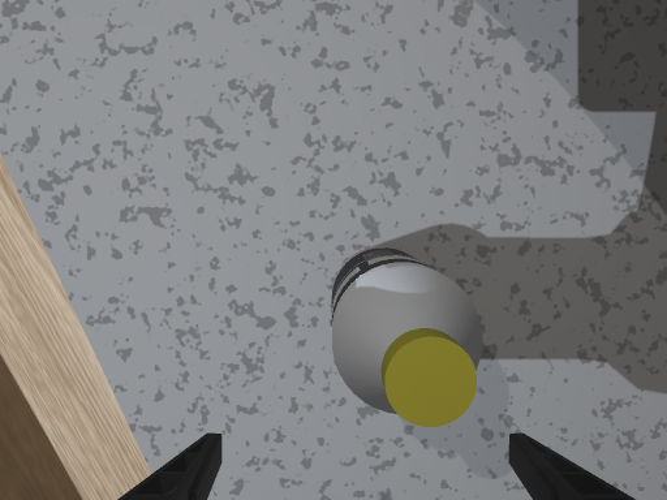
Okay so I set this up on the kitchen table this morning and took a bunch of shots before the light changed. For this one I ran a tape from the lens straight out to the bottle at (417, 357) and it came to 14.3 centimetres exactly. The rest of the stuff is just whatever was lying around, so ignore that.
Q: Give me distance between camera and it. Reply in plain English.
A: That's given as 14.3 centimetres.
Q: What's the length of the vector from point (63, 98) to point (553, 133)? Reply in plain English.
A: Straight line: 25 centimetres.
